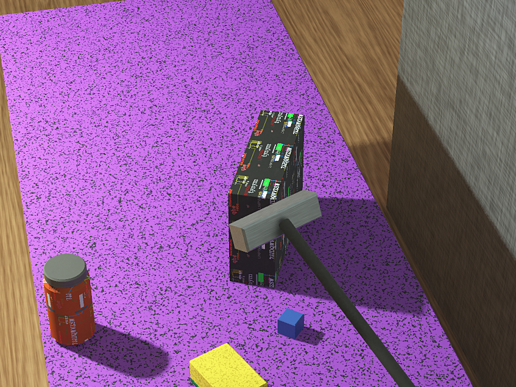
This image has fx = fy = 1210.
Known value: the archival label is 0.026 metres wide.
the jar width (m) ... 0.06
